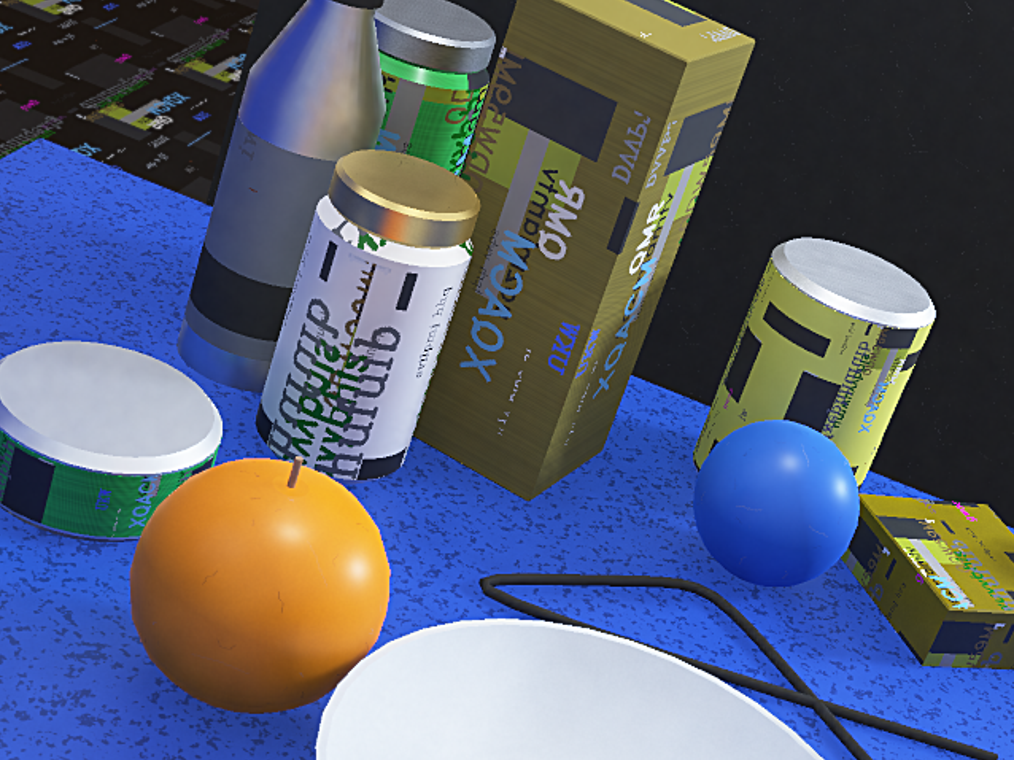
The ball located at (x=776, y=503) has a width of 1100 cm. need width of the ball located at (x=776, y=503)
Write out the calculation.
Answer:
1100 cm can't be right, so I'll go by the picture.
Depth ≈ 75.0 cm
Endpoints: (717, 444), (835, 562)
Span in the image = √((835 − 717)² + (562 − 444)²) = 167 px
Focal length ≈ 1910 px
Physical span = depth × span in the image ÷ focal length = 75.0 × 167 ÷ 1910 = 6.6 cm
